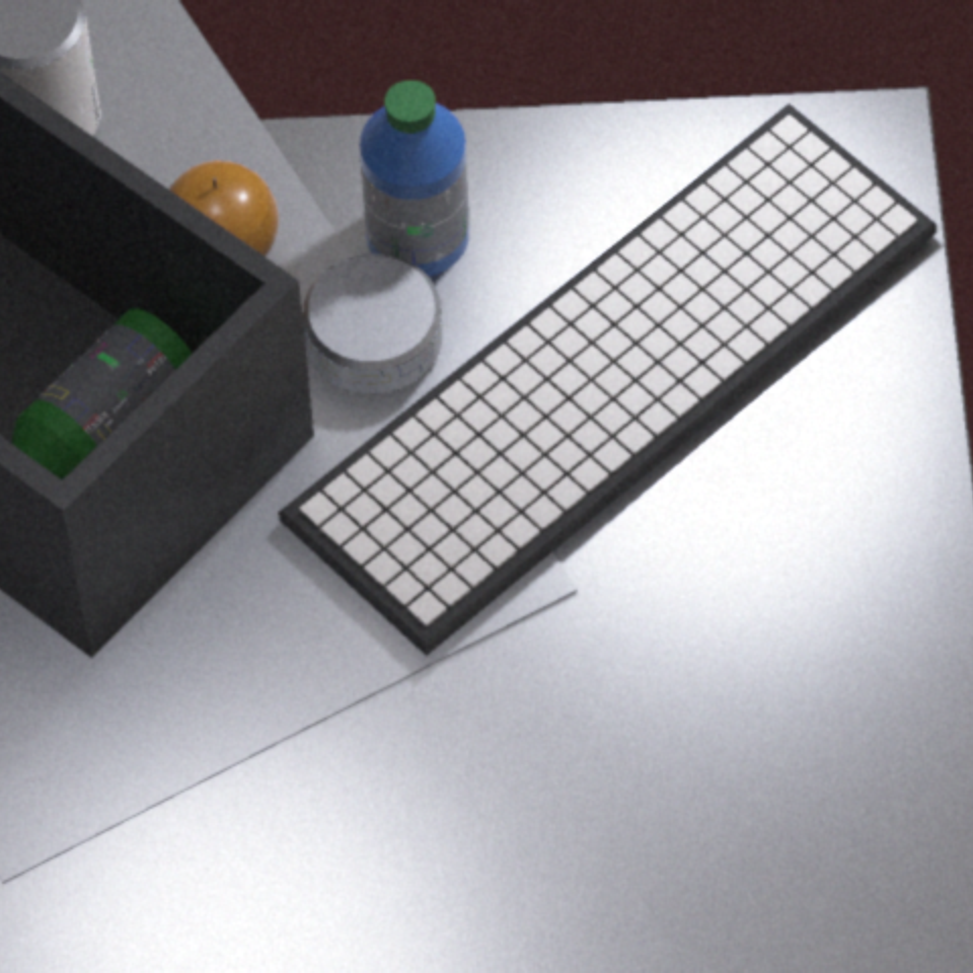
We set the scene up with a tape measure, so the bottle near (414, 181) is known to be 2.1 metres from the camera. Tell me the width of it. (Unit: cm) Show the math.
Distance from the camera = 210.0 cm (as stated)
Endpoints: (361, 181), (466, 175)
Apparent span = √((466 - 361)² + (181 - 175)²) = 105 px
Focal length ≈ 4630 px
True span = distance from the camera · apparent span / focal length = 210.0 · 105 / 4630 = 4.8 cm
